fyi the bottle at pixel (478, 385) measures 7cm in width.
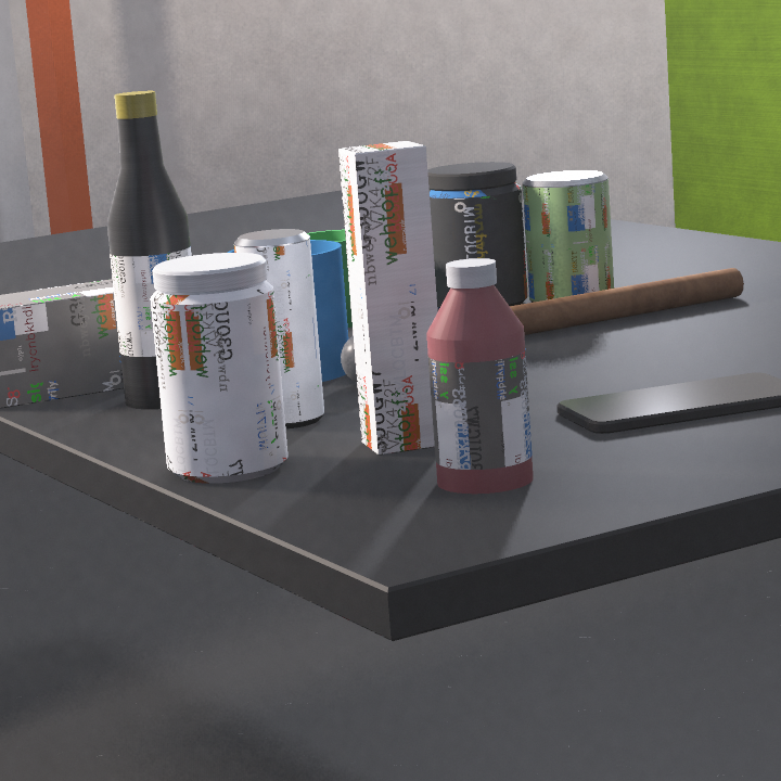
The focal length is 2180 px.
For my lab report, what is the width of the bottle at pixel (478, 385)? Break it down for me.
Actual span = 7.0 cm (as stated)
No estimate is needed, so the answer is 7.0 cm.
